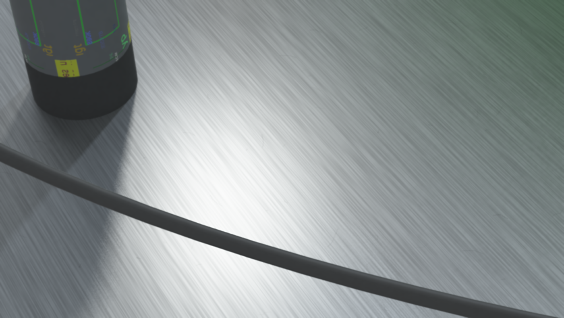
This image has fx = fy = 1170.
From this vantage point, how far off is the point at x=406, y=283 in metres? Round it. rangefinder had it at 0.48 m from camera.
0.48
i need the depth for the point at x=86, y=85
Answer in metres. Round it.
0.93
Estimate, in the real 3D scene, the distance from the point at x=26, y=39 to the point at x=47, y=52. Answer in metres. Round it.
0.02
